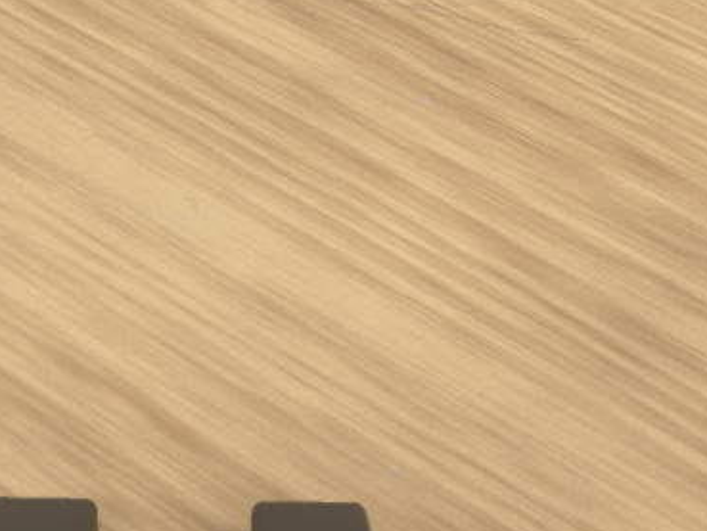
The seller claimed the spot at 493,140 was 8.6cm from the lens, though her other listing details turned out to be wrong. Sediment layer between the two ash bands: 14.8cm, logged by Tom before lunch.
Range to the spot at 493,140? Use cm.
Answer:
16.3cm
